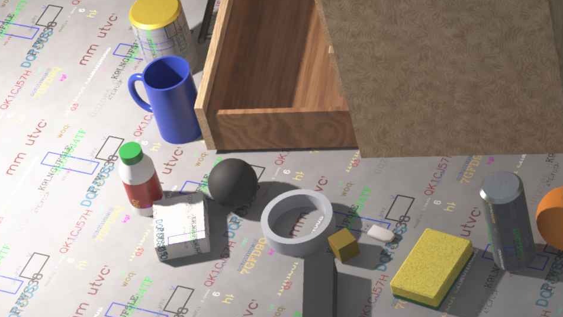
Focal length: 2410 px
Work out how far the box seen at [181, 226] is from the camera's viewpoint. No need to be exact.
10 feet
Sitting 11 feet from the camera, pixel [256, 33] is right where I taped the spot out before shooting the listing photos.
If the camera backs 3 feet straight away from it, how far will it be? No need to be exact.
14 feet
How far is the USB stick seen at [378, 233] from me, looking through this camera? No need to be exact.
10 feet
